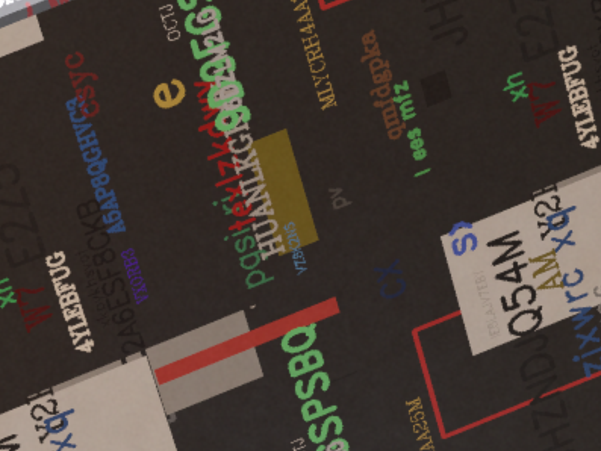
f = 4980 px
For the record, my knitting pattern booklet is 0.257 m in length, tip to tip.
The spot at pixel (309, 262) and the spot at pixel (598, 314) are 0.039 m apart.
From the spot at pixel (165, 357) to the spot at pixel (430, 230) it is 0.034 m.
